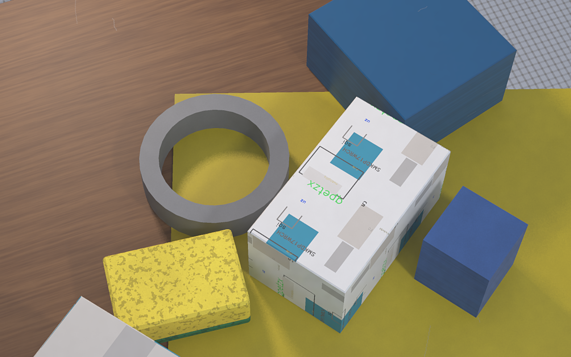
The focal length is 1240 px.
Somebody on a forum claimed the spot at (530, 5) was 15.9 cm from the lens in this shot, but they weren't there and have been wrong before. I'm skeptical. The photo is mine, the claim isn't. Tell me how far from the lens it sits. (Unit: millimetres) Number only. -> 1863
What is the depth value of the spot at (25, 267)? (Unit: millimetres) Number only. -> 831
